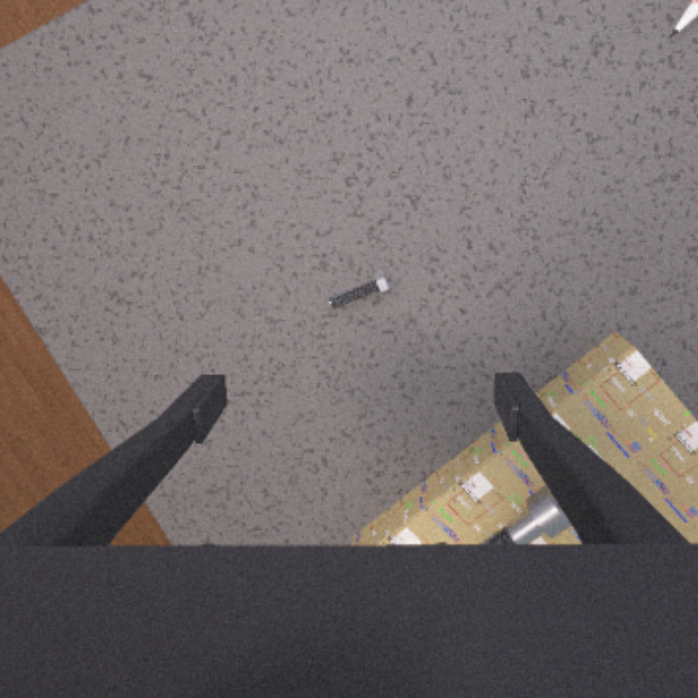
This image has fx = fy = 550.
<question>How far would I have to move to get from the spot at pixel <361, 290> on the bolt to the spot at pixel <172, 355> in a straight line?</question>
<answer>My estimate is 12.9 centimeters.</answer>
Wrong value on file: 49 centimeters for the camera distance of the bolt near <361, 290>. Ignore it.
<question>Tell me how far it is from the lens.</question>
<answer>I'd estimate 32 centimeters.</answer>
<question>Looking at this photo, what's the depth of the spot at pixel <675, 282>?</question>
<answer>It's roughly 31.3 centimeters from the lens.</answer>
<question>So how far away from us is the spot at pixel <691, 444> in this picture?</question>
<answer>About 31.7 centimeters from the camera.</answer>
